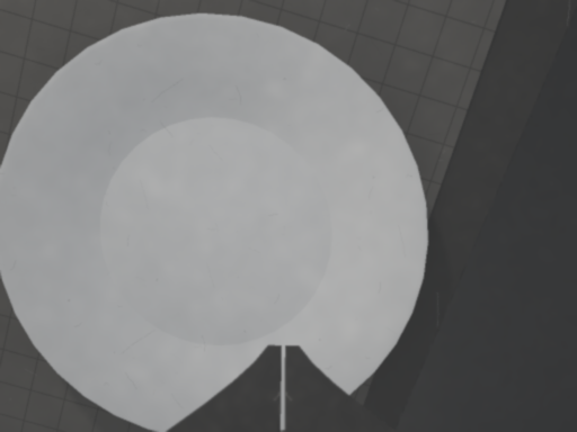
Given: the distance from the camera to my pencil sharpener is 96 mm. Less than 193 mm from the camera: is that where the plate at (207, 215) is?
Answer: No.
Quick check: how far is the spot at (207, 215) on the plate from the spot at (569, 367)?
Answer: 1065 mm.
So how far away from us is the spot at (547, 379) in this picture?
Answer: 1016 mm.
